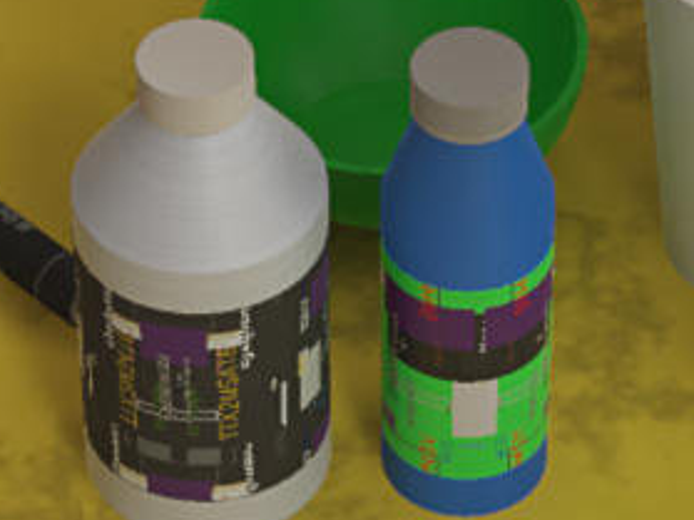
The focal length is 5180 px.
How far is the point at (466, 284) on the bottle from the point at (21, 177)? About 0.2 m.
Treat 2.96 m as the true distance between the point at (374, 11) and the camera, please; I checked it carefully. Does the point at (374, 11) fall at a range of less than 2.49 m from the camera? No.
